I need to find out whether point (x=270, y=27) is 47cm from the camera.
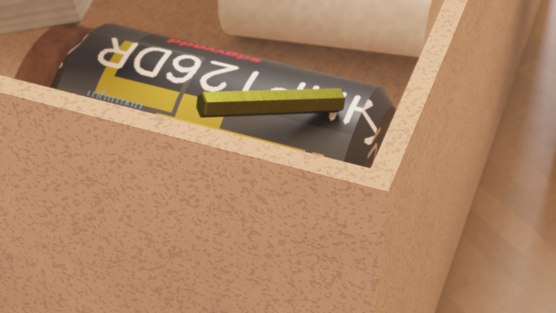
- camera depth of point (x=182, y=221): 30.7cm.
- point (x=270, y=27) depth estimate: 55.8cm.
